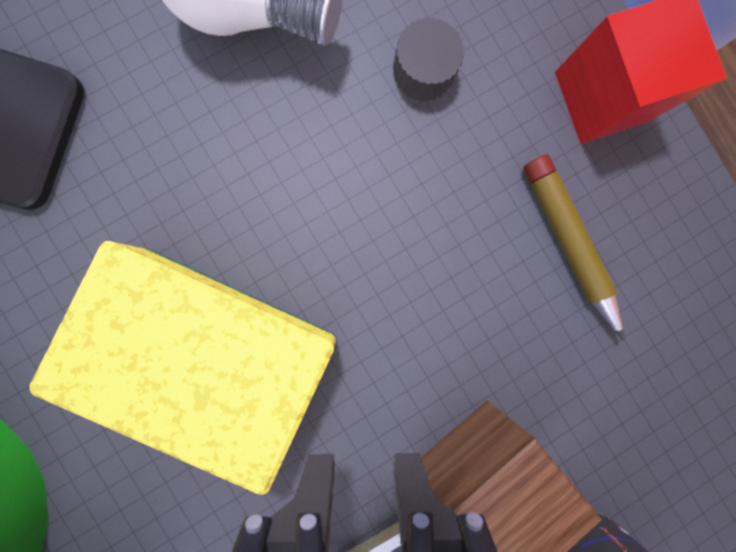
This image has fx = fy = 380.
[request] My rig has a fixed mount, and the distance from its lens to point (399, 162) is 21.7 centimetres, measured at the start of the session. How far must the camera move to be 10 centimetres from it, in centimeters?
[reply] 11.7
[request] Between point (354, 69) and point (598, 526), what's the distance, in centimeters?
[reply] 28.2
